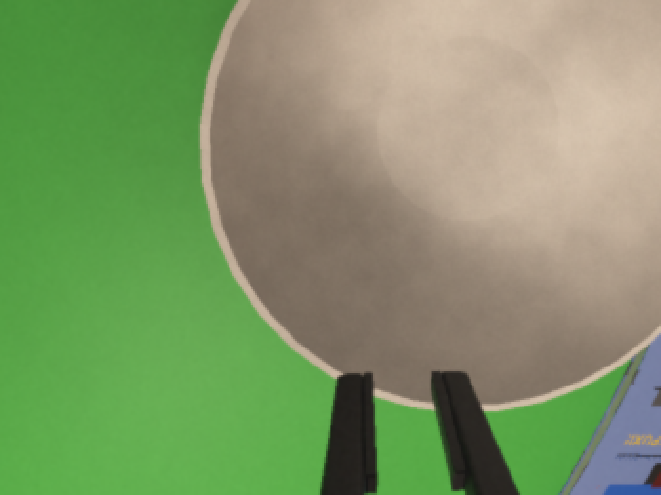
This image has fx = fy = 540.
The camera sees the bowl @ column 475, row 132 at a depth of 0.2 metres.
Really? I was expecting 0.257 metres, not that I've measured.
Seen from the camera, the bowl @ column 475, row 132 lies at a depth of 0.2 metres.
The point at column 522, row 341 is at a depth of 0.195 metres.
